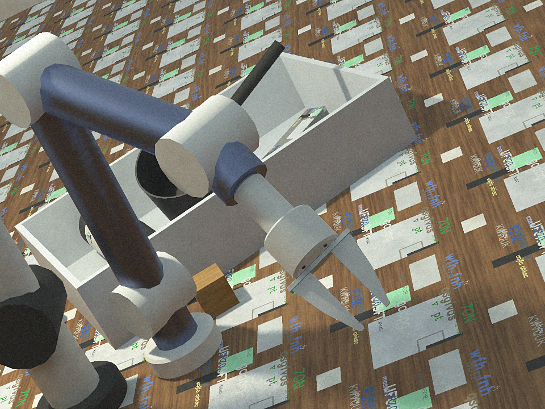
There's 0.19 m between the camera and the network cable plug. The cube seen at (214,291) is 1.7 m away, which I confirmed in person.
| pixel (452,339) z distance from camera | 1.4 m |
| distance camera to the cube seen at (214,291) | 1.7 m |
